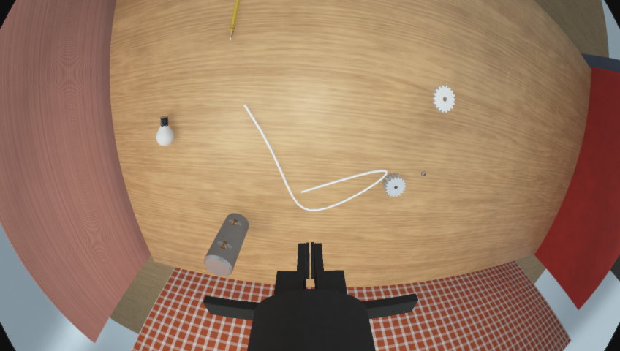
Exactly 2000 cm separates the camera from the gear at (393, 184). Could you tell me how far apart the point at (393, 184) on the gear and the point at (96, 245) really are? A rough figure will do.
69 cm
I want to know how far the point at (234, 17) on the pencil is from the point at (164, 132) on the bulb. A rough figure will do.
24 cm
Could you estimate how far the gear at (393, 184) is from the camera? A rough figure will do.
2000 cm can't be right. It looks like about 37 cm.
